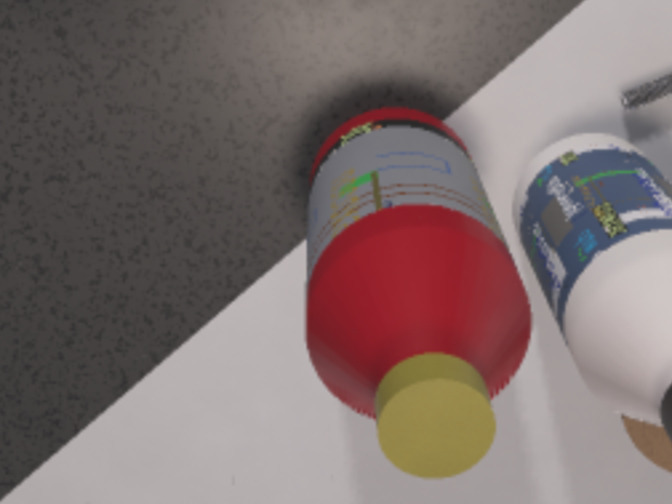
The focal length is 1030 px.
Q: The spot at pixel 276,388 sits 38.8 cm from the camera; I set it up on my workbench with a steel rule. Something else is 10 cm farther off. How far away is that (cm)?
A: 48.8 cm
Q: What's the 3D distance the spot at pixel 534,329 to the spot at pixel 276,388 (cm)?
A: 9.9 cm
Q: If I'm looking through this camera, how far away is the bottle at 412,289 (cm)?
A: 24 cm
